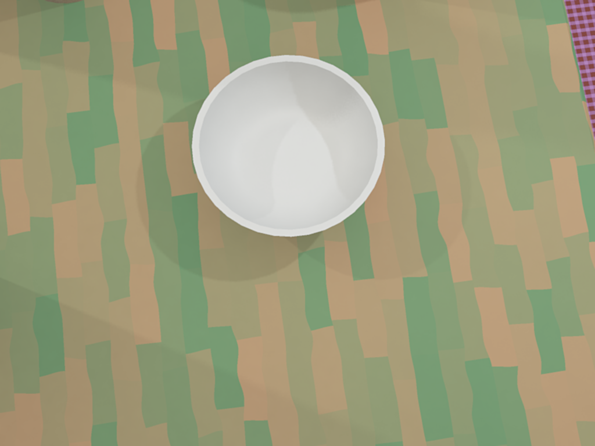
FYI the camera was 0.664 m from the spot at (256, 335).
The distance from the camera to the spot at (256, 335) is 0.664 m.
